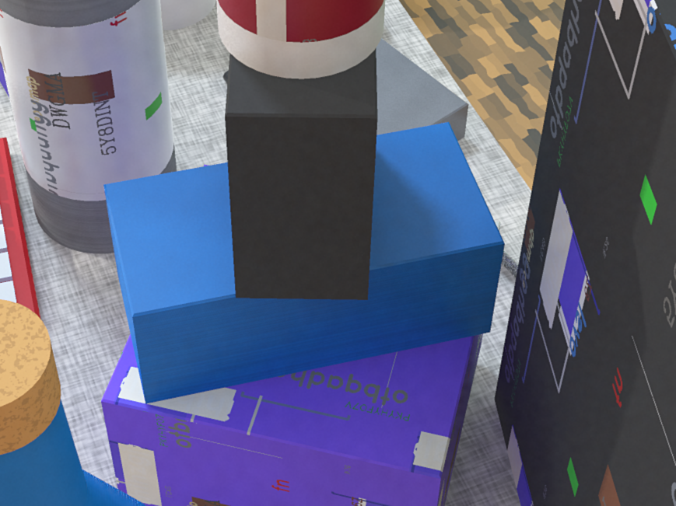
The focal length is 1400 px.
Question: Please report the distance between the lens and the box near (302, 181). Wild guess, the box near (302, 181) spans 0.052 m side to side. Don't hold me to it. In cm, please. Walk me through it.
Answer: True size ≈ 4.6 cm
Opposite edges: (228, 177), (374, 174)
Size in pixels = √((374 − 228)² + (177 − 174)²) = 146 px
Distance from the camera = focal length × true size / size in pixels = 1400 × 4.6 / 146 = 44.1 cm
